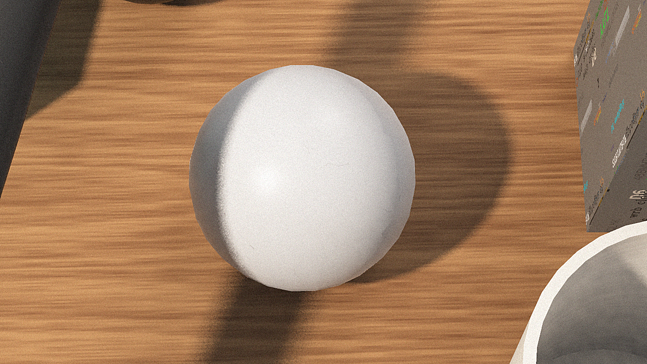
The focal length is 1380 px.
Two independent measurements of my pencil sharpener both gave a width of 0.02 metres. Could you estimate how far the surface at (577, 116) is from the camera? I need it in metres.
0.45 metres
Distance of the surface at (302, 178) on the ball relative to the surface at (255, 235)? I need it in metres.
0.02 metres
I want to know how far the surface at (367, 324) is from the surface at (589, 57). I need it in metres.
0.11 metres
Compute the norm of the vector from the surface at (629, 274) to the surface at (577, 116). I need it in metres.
0.11 metres
